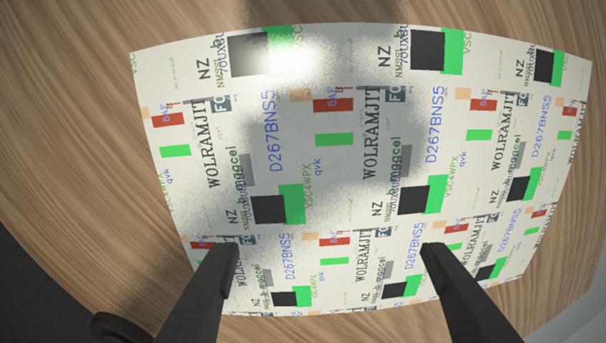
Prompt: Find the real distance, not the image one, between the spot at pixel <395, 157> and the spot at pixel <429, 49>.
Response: Roughly 2.4 inches.

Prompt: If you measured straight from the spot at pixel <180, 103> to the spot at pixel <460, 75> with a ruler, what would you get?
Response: Roughly 5.7 inches.

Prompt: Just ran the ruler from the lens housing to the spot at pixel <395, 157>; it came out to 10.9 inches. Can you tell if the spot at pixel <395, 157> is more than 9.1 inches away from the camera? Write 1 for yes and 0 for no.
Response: 1

